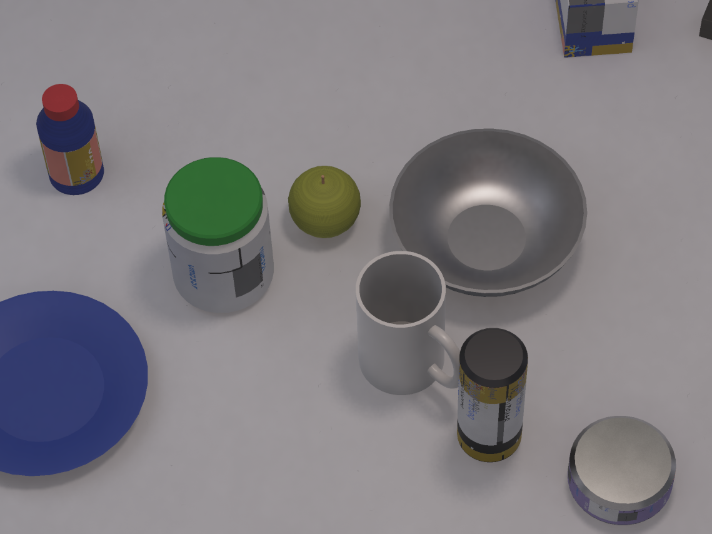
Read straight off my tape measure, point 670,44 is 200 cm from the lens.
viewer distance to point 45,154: 189 cm
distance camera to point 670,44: 200 cm
